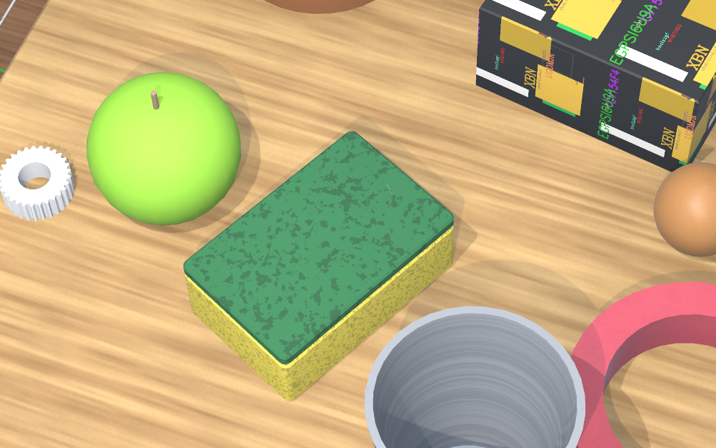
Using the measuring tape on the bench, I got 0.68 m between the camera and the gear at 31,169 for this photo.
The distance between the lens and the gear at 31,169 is 0.68 m.
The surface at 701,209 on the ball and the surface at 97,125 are 0.201 m apart.
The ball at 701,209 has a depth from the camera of 0.637 m.
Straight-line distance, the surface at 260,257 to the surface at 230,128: 0.049 m.
